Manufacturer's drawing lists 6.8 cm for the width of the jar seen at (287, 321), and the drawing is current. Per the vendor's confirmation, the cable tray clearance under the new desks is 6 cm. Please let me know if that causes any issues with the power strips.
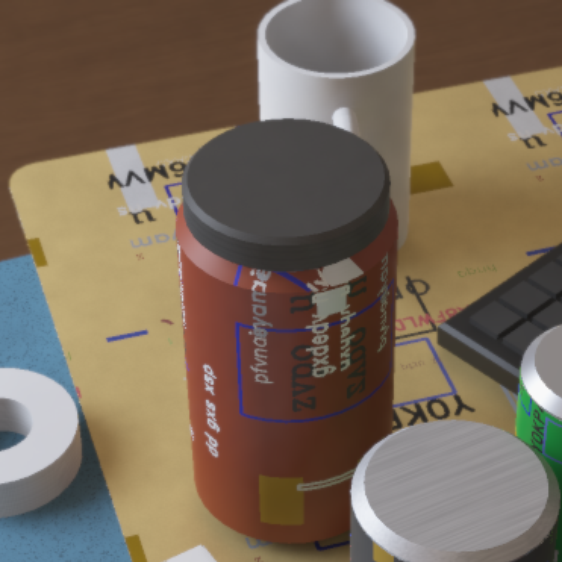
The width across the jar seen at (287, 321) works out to 6.8 cm.
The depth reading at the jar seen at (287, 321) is 59.3 cm.
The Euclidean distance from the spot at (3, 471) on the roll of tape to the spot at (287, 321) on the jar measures 13.8 cm.
